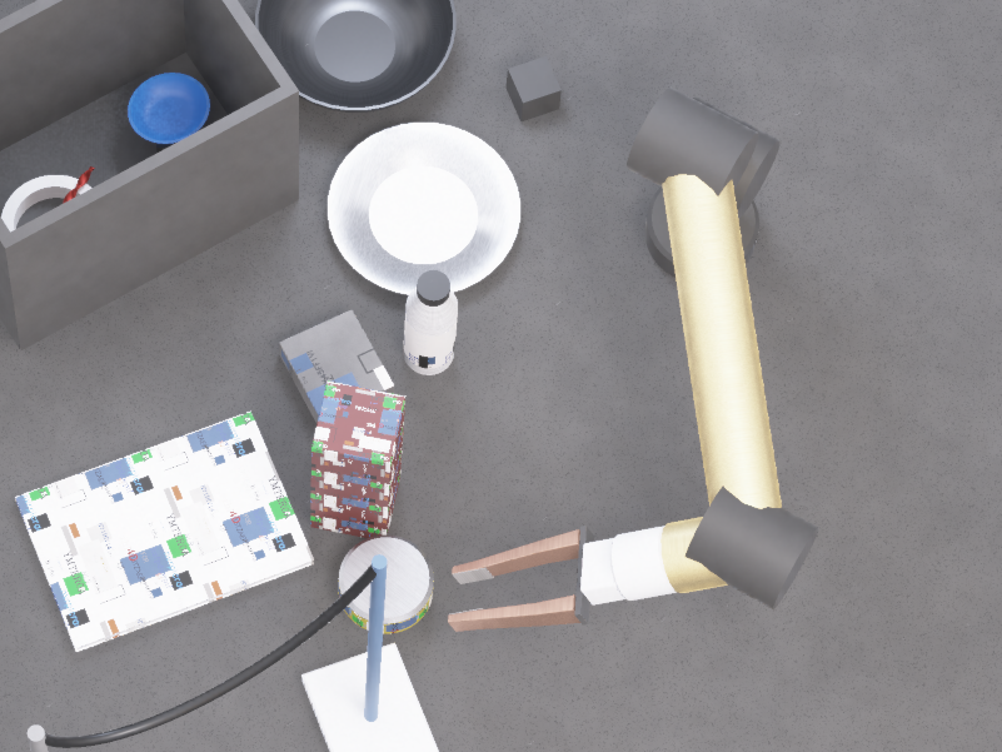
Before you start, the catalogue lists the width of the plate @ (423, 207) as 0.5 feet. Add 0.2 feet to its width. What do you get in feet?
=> 0.7 feet.
